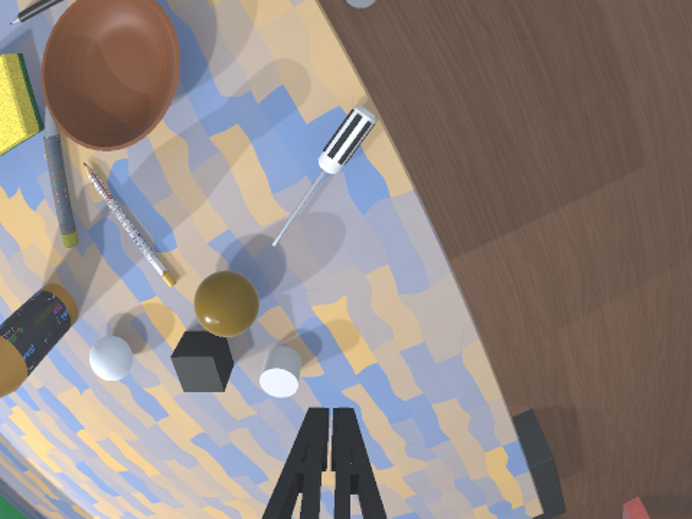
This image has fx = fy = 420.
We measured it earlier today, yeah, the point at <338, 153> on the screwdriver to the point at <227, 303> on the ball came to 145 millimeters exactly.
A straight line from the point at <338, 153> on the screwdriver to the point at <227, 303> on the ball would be 145 millimeters long.
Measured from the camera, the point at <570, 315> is 1548 millimeters away.
